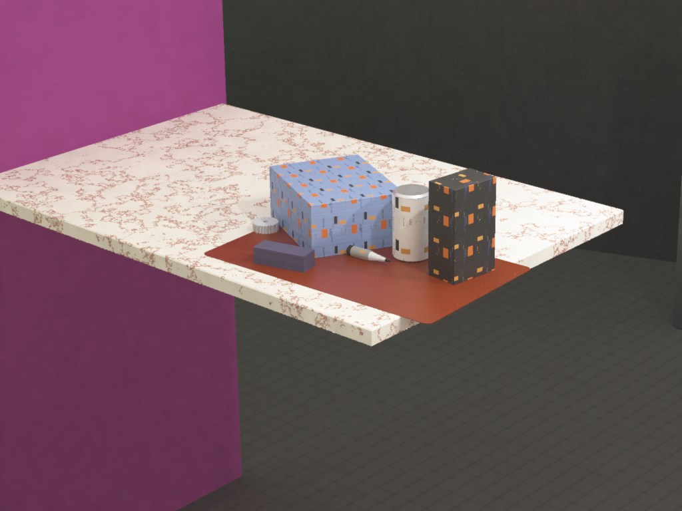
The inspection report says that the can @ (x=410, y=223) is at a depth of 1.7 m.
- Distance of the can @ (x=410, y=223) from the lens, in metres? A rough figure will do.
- 1.7 m
